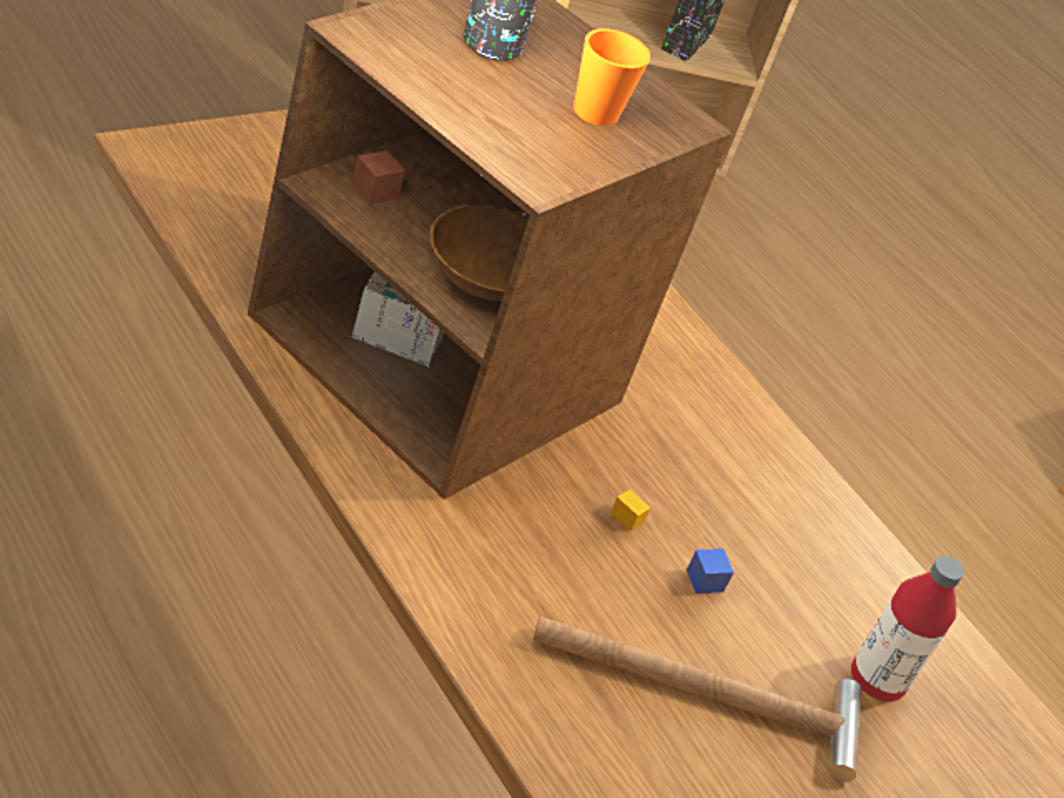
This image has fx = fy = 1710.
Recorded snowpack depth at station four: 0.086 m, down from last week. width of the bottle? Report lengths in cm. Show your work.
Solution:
Distance from the camera ≈ 170.4 cm
Edge pixels: (885, 609), (938, 644)
Apparent span = sqrt((938 - 885)^2 + (644 - 609)^2) = 64 px
True span = distance from the camera * apparent span / focal length = 170.4 * 64 / 1710 = 6.4 cm
